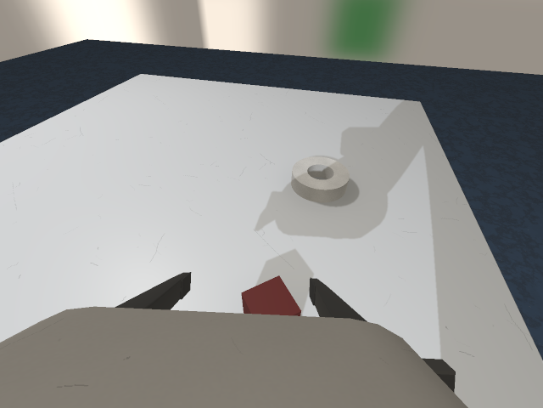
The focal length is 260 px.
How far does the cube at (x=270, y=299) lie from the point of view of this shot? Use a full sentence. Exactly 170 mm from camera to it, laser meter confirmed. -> The cube at (x=270, y=299) sits 170 mm from the camera.
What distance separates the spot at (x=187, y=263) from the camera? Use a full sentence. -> The spot at (x=187, y=263) sits 223 mm from the camera.
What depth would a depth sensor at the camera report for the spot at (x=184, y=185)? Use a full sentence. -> Seen from the camera, the spot at (x=184, y=185) lies at a depth of 302 mm.
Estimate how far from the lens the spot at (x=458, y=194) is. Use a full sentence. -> The camera is separated from the spot at (x=458, y=194) by 299 mm.
